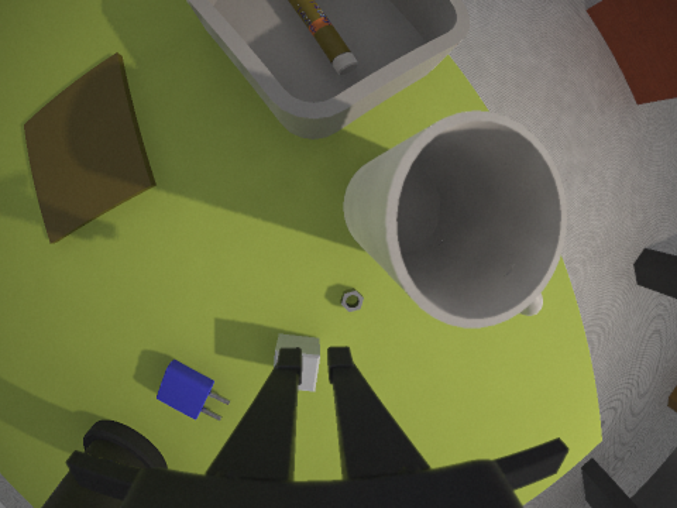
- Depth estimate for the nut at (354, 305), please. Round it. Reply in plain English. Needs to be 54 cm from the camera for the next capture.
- Depth: 20 cm.
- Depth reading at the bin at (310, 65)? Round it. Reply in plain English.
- Maybe 17 cm.
